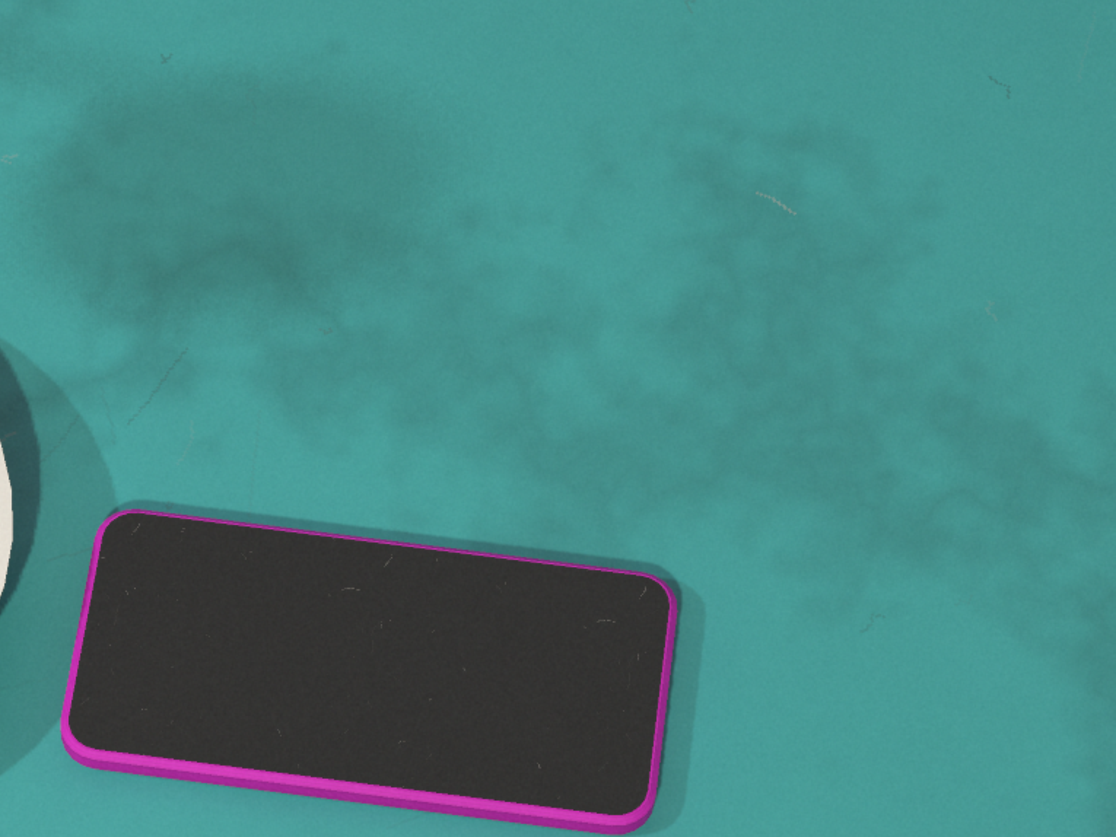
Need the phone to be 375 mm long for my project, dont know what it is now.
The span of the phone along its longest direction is 142 mm.
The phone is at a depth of 1137 mm.
